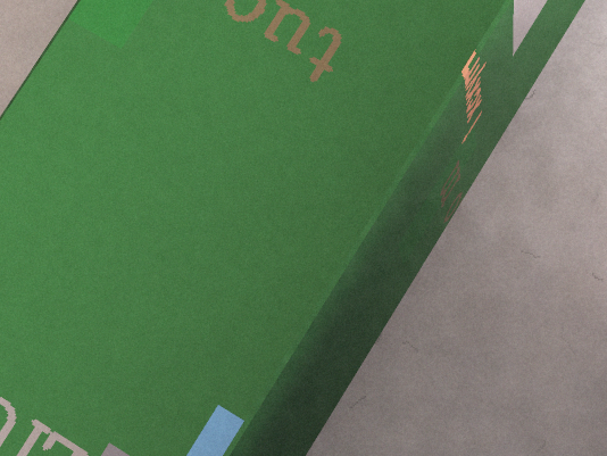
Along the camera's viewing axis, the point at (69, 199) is 12 inches out.
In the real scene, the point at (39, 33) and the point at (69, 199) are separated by 4 inches, point to point.
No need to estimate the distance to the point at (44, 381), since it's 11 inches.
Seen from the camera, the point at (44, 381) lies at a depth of 11 inches.
